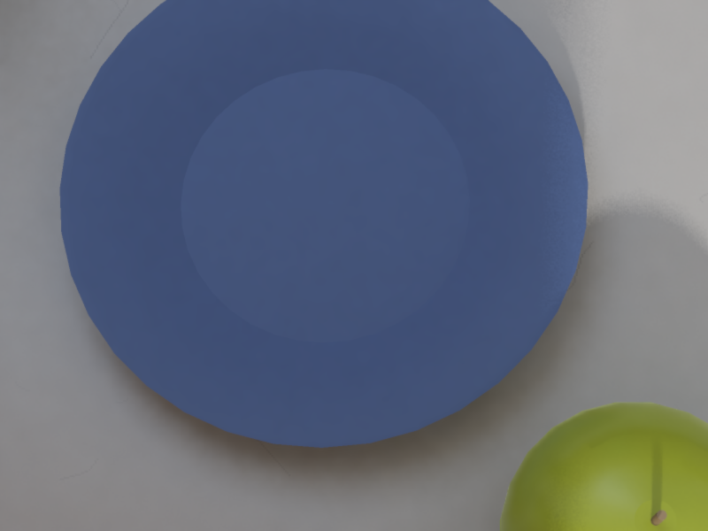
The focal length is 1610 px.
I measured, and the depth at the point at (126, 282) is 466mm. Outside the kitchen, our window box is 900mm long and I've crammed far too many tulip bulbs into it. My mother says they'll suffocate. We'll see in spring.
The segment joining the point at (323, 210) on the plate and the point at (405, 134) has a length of 35mm.
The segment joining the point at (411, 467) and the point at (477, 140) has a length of 100mm.
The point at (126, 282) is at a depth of 466mm.
